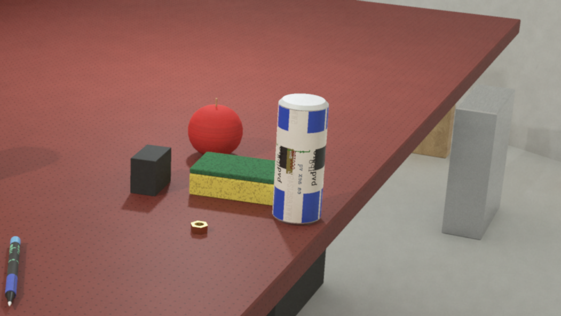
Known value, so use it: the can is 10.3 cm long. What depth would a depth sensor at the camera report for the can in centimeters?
about 86.5 cm
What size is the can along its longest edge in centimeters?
10.3 cm
